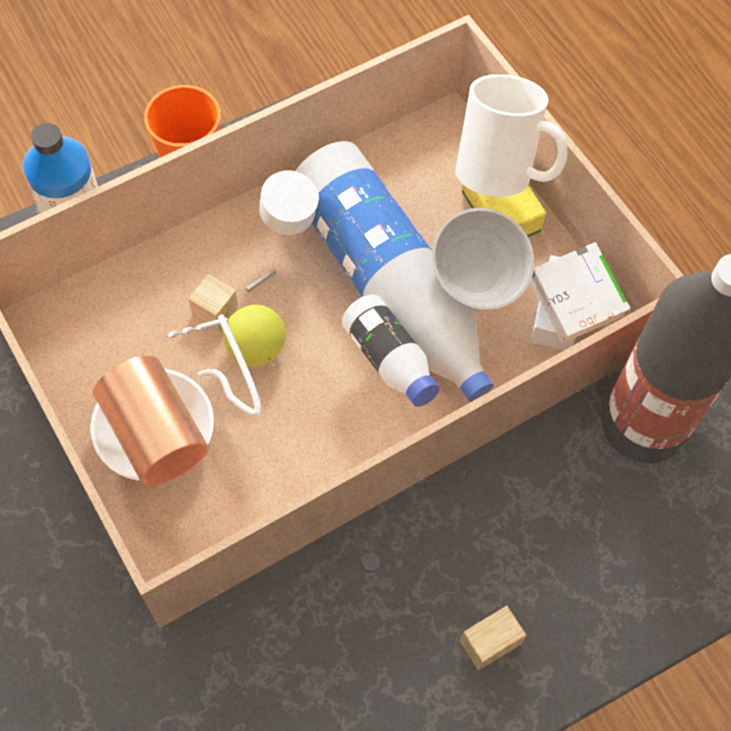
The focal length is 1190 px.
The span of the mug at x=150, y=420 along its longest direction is 4.9 in.
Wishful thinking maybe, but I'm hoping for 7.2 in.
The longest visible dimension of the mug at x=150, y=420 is 4.9 in.
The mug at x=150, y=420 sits 43.1 in from the camera.
